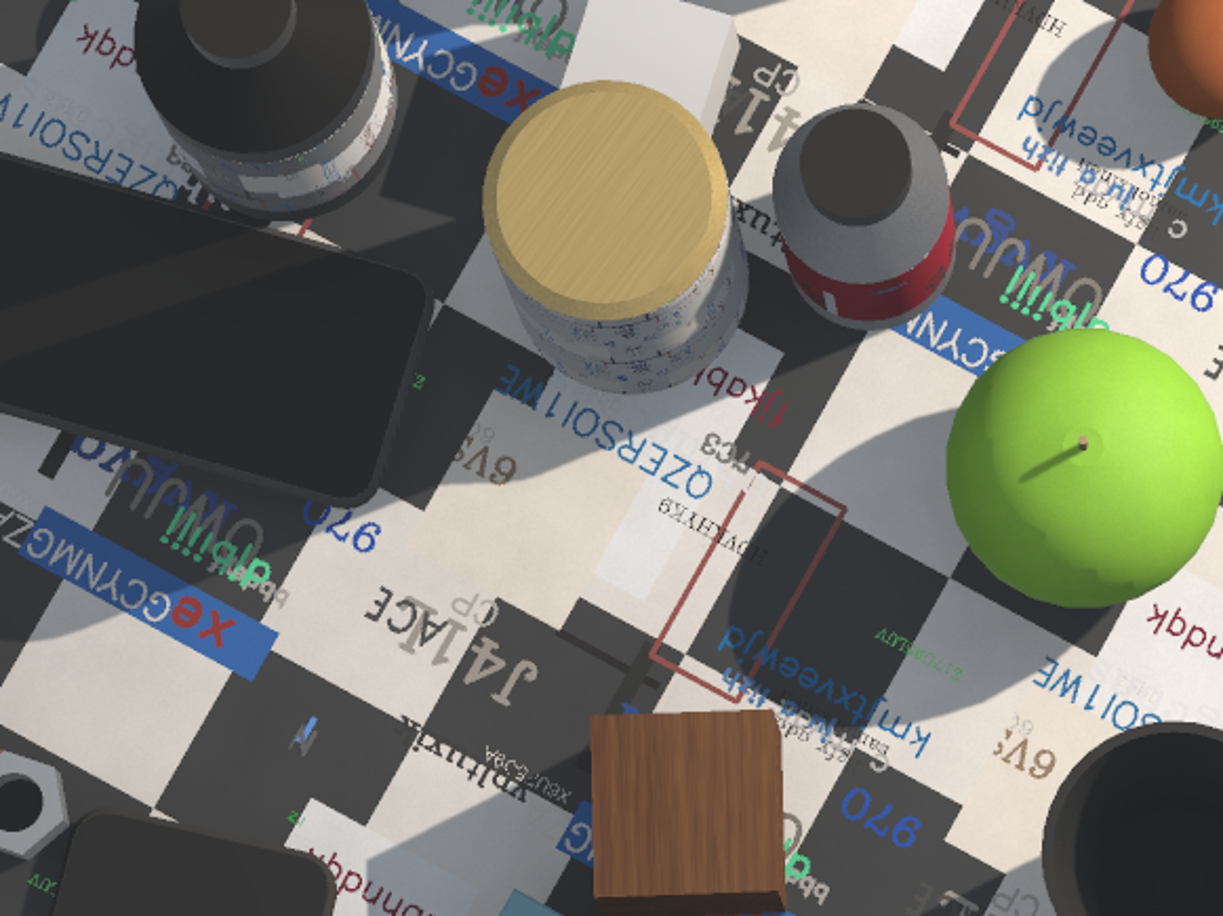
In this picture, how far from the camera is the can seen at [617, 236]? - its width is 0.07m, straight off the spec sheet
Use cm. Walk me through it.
Physical size = 7.0 cm, as given
Edge pixels: (503, 275), (730, 199)
Size in pixels = sqrt((730 - 503)^2 + (275 - 199)^2) = 239 px
Focal length ≈ 8870 px
Distance = focal length * physical size / size in pixels = 8870 * 7.0 / 239 = 259.8 cm
